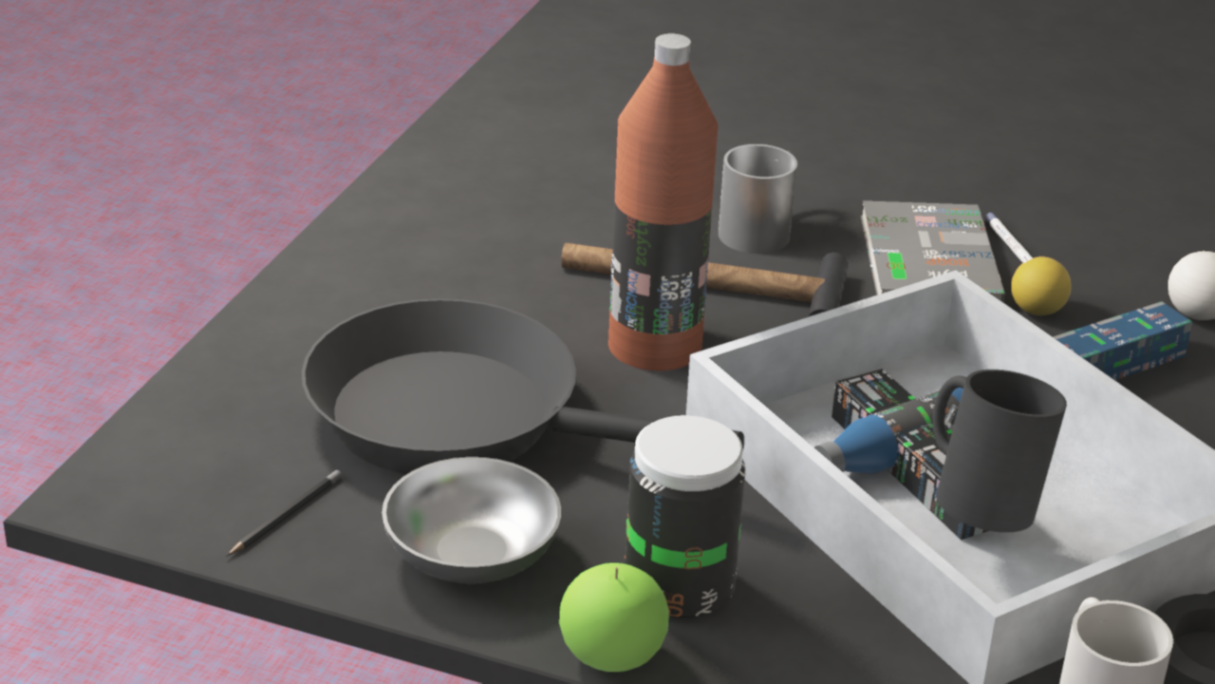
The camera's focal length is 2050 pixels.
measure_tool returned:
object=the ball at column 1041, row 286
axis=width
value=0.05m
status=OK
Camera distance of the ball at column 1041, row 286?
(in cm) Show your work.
Physical size = 5.0 cm (from the question)
Edge pixels: (1012, 286), (1071, 286)
Size in pixels = 1071 - 1012 = 59 px
Distance from the camera = focal length × physical size / size in pixels = 2050 × 5.0 / 59 = 173.7 cm
